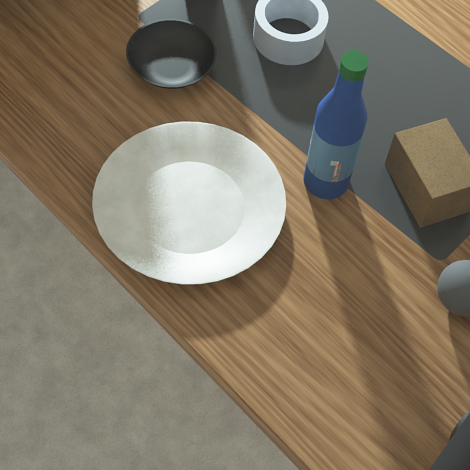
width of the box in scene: 99 mm
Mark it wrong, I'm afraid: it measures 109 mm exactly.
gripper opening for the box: 109 mm
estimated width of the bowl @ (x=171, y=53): 135 mm
